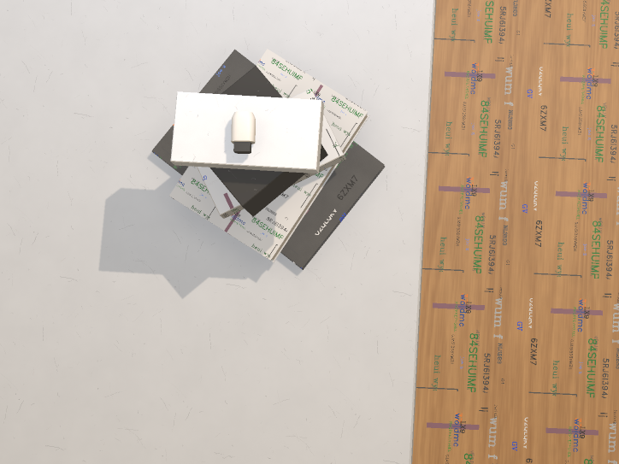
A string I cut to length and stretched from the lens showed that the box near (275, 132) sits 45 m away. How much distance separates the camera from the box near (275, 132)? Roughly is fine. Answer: Roughly 1.8 m. The 45 m figure must have the wrong number or unit.
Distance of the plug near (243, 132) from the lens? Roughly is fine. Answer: 1.8 m
